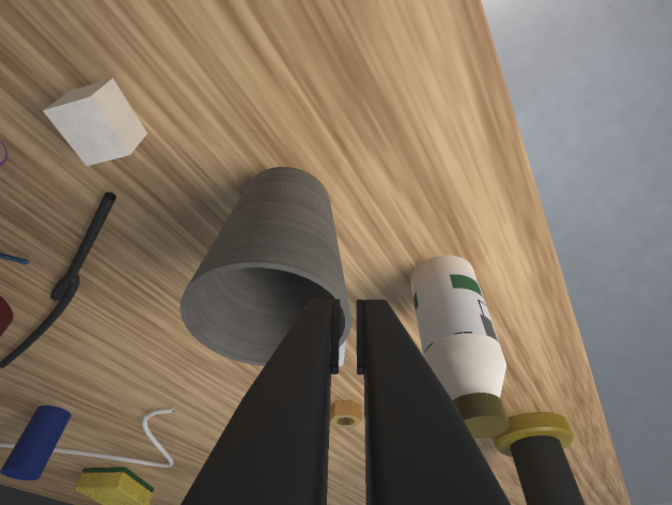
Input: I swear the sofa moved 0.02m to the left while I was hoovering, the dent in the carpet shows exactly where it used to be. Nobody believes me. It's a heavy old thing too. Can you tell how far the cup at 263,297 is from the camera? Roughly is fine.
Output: Somewhere near 0.23m.
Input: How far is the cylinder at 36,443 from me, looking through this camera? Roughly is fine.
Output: I'd say 0.42m.
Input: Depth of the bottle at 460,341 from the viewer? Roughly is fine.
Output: About 0.23m.
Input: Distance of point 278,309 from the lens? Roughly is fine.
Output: Maybe 0.23m.
